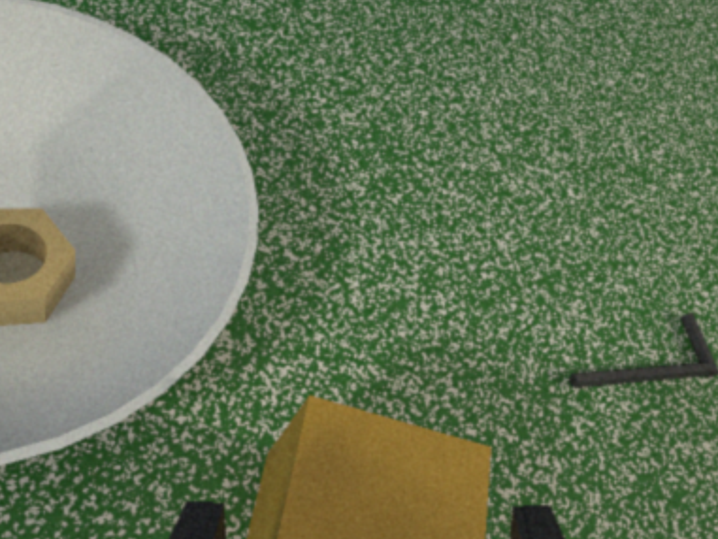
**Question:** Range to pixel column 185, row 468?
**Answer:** 9 inches

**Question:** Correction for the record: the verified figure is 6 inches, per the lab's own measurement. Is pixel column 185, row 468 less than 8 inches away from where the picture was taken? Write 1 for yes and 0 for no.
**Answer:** 1

